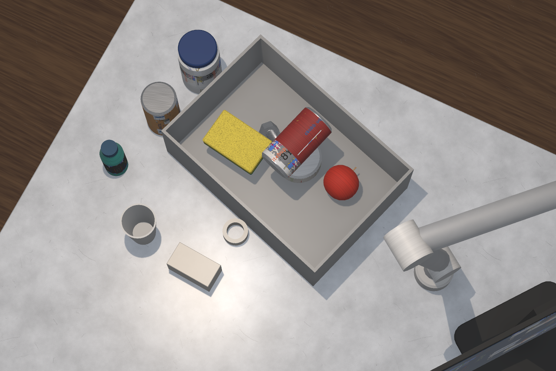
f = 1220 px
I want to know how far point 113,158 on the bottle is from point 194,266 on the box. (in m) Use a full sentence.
Taking depth into account, point 113,158 on the bottle and point 194,266 on the box are 0.25 meters apart.
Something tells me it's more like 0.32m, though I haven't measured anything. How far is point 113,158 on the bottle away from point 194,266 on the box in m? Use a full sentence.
Going straight from point 113,158 on the bottle to point 194,266 on the box covers 0.25 meters.
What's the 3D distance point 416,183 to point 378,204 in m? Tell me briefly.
Going straight from point 416,183 to point 378,204 covers 0.16 meters.
